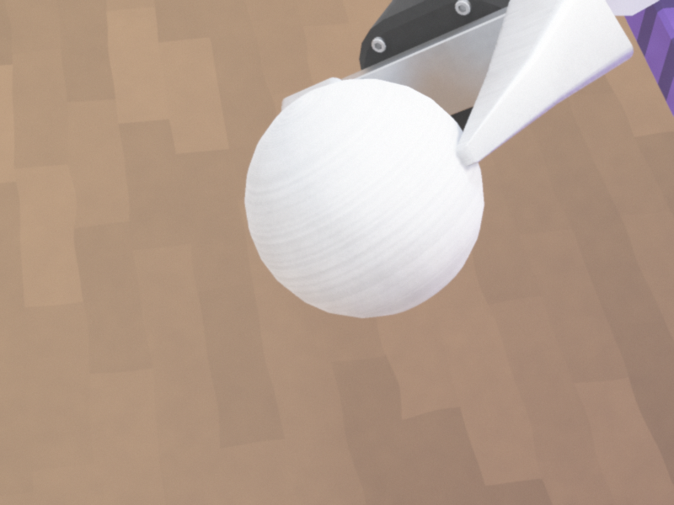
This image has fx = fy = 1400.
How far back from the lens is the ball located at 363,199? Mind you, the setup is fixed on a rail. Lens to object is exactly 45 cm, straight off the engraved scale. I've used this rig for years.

45 cm

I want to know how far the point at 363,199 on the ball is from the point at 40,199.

around 151.8 cm

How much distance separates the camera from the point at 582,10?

around 48.8 cm

